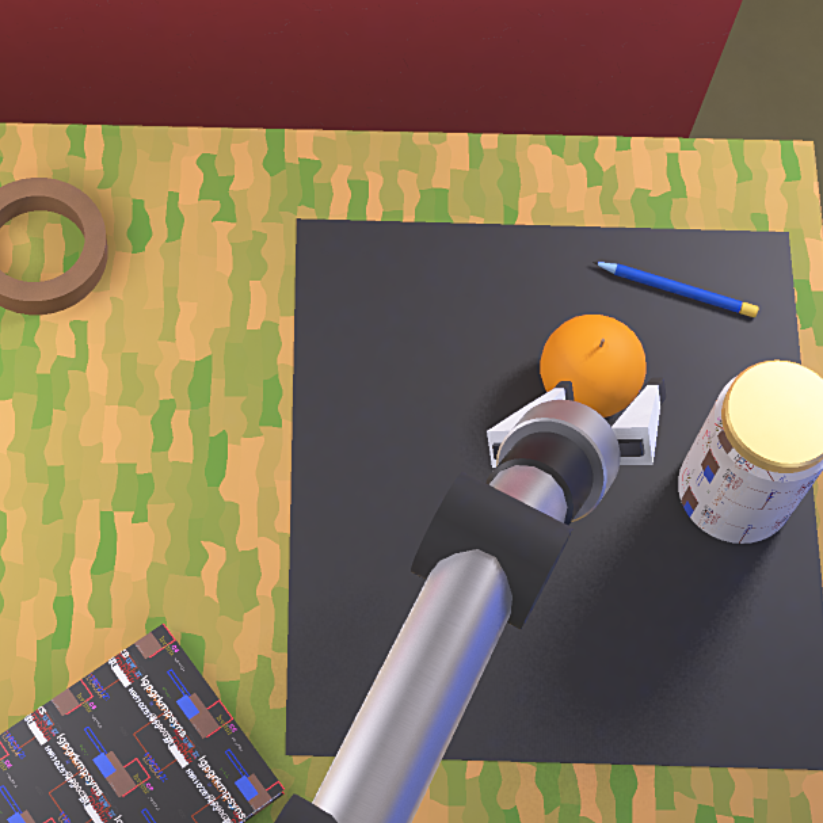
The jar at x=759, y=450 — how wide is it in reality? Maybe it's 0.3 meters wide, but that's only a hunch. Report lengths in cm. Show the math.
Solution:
Depth ~ 135.7 cm
Opposite edges: (706, 422), (814, 481)
Size in pixels = sqrt((814 - 706)**2 + (481 - 422)**2) = 123 px
Focal length ~ 1990 px
Actual size = depth * size in pixels / focal length = 135.7 * 123 / 1990 = 8.4 cm
